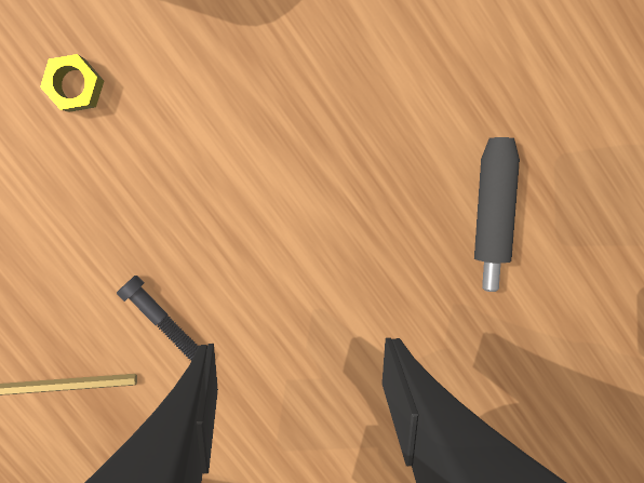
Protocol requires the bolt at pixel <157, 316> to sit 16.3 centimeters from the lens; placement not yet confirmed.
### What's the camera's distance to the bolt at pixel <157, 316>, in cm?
18.4 centimeters

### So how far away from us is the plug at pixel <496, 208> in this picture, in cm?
18.7 centimeters

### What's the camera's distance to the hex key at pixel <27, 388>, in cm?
18.5 centimeters

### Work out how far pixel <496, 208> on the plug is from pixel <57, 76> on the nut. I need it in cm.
15.1 centimeters

